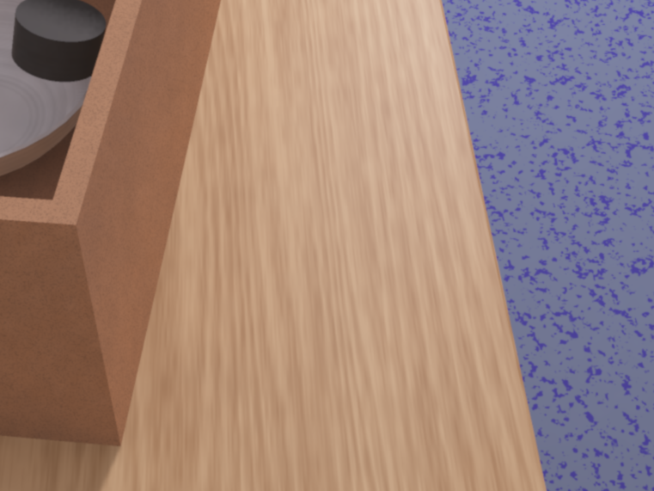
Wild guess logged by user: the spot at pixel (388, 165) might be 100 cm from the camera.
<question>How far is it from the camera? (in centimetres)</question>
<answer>76.9</answer>
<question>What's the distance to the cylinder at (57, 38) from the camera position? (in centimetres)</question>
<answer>70.6</answer>
